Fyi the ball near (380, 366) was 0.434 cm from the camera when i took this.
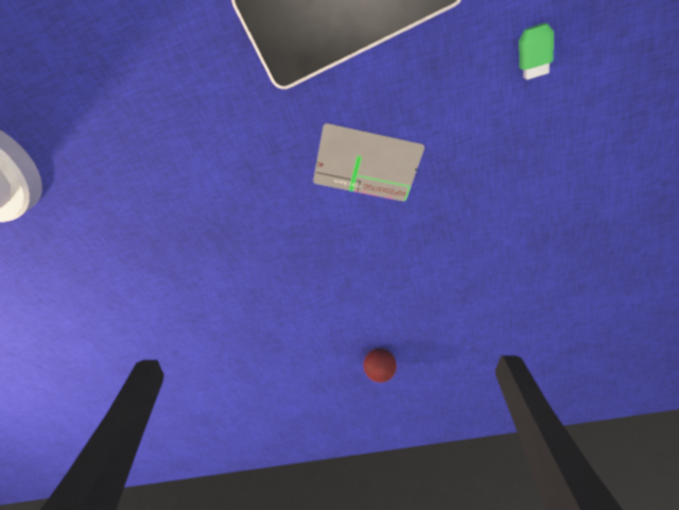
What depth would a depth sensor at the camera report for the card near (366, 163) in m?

I'd say 0.325 meters.

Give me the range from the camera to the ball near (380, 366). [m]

0.434 cm can't be right. It looks like about 0.434 meters.

